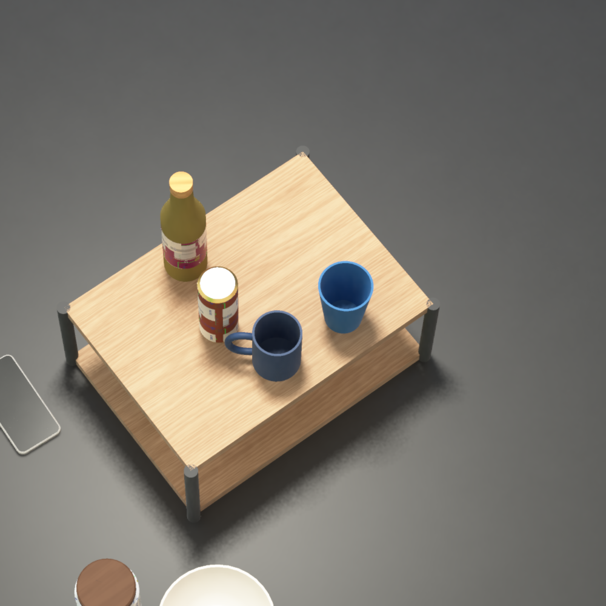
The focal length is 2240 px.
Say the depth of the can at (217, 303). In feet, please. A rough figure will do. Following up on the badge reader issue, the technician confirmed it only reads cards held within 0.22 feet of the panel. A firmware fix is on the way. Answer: 10
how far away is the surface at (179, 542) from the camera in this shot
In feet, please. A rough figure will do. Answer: 10
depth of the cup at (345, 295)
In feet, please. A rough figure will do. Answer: 10
